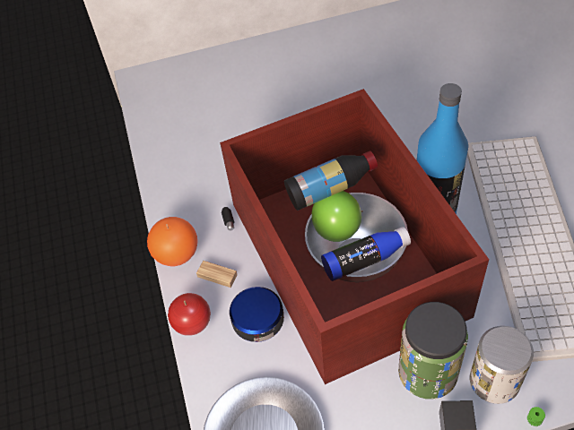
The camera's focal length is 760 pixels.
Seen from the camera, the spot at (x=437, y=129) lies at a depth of 1119 millimetres.
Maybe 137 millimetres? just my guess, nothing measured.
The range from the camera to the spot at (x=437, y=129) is 1119 millimetres.
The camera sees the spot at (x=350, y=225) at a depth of 1190 millimetres.
